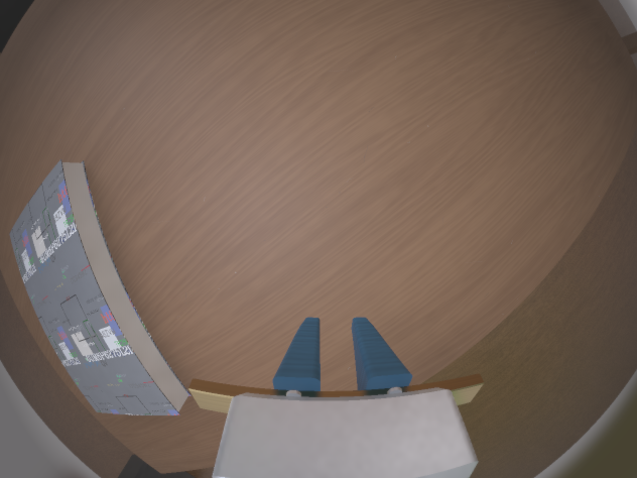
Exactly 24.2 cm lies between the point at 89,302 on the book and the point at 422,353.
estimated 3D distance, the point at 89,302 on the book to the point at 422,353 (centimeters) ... 24.2
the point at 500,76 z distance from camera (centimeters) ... 12.1
